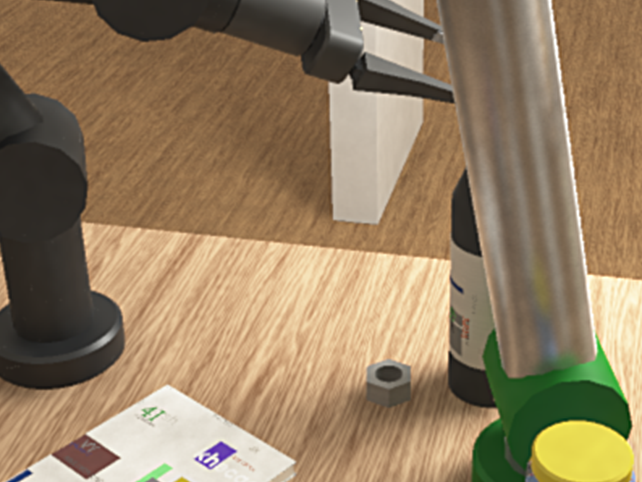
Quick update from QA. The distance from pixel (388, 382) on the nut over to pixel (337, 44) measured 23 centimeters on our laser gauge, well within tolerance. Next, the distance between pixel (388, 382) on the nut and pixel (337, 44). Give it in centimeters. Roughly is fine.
23 centimeters
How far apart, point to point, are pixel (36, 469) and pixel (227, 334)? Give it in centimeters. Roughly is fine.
19 centimeters
